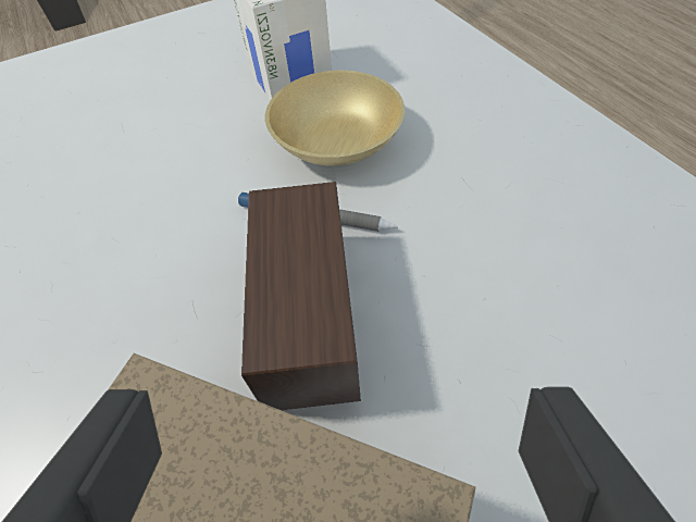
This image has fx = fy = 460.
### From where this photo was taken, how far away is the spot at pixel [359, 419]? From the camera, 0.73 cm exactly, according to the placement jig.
That 0.73 cm doesn't fit this picture. I'd estimate 22.5 cm.

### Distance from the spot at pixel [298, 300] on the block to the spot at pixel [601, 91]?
about 190.5 cm

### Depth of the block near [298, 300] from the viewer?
about 20.9 cm

